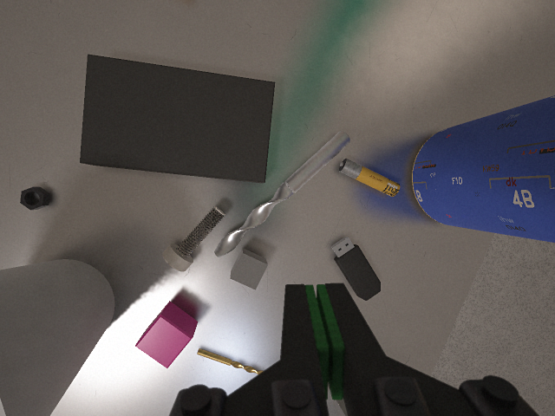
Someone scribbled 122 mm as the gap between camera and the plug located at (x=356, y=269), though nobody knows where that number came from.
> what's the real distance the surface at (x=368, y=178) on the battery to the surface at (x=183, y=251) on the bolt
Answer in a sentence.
The segment joining the surface at (x=368, y=178) on the battery and the surface at (x=183, y=251) on the bolt has a length of 135 mm.
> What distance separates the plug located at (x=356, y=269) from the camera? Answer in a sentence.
The depth of the plug located at (x=356, y=269) is 215 mm.
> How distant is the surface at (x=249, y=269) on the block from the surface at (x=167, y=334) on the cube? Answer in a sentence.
The segment joining the surface at (x=167, y=334) on the cube and the surface at (x=249, y=269) on the block has a length of 63 mm.
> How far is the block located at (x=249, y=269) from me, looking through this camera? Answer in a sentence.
The z-distance from the camera to the block located at (x=249, y=269) is 195 mm.
